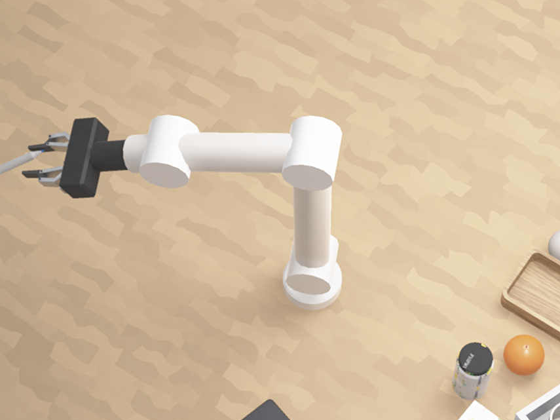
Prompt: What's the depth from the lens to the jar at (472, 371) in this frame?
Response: 2.82 metres

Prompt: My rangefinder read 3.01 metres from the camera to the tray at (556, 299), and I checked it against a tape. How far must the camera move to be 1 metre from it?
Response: 2.01 metres

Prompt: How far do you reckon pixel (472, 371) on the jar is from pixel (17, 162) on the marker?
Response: 0.88 metres

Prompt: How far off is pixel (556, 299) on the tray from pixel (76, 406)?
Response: 0.92 metres

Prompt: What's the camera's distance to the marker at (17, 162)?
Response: 2.8 metres

